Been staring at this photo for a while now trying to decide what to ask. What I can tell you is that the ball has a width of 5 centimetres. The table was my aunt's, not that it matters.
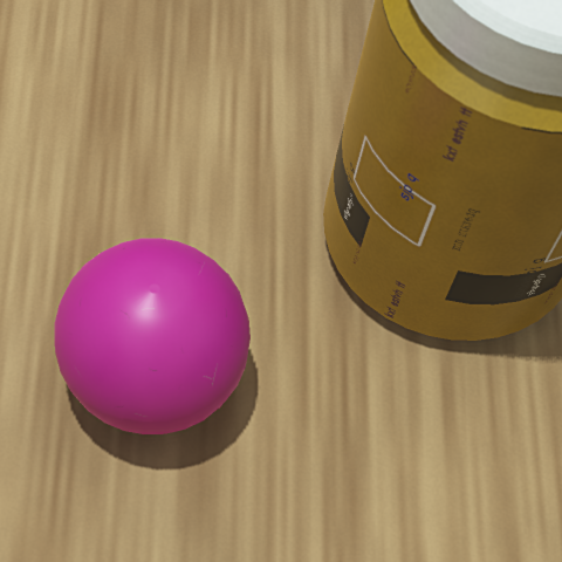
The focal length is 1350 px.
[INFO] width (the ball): 5 centimetres
